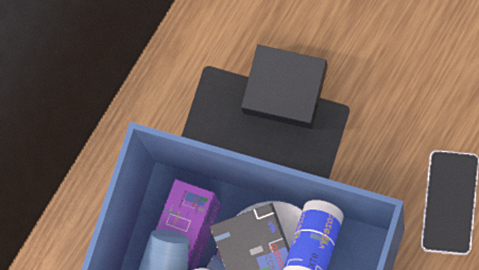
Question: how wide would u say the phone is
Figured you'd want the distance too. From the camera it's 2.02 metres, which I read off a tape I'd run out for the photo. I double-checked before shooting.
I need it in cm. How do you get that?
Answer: Depth ≈ 202.0 cm, as given
Edge pixels: (426, 200), (474, 205)
Span in the image = √((474 - 426)² + (205 - 200)²) = 48 px
Focal length ≈ 1920 px
Real span = depth × span in the image / focal length = 202.0 × 48 / 1920 = 5.0 cm
